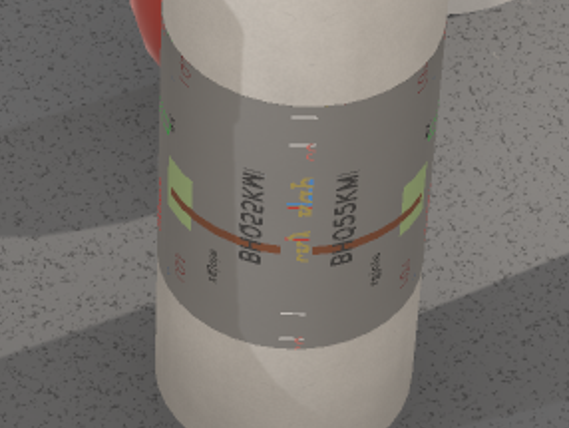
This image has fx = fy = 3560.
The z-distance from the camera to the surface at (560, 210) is 87 centimetres.
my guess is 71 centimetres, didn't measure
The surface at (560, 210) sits 87 centimetres from the camera.
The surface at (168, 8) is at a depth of 74 centimetres.
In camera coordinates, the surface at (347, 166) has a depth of 74 centimetres.
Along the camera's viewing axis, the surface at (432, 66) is 74 centimetres out.
